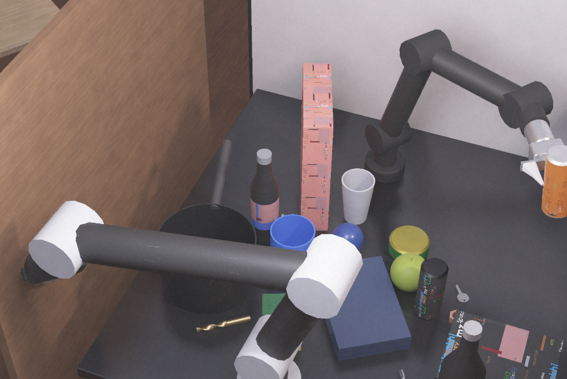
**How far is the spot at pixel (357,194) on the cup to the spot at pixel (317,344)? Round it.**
roughly 1 foot

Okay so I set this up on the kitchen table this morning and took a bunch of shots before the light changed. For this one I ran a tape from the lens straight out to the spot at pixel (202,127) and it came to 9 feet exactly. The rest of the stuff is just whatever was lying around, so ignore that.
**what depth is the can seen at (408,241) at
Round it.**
roughly 7 feet

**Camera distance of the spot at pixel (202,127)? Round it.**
9 feet

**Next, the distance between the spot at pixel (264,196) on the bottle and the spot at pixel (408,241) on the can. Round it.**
roughly 1 foot

